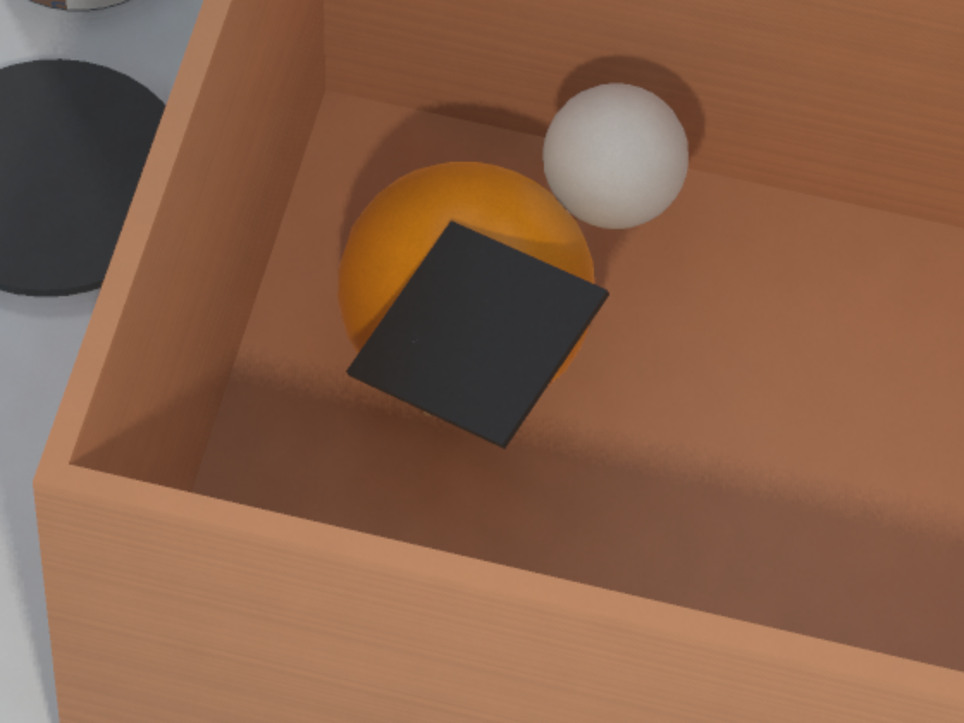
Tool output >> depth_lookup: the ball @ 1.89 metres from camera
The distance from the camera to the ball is 1.89 metres.
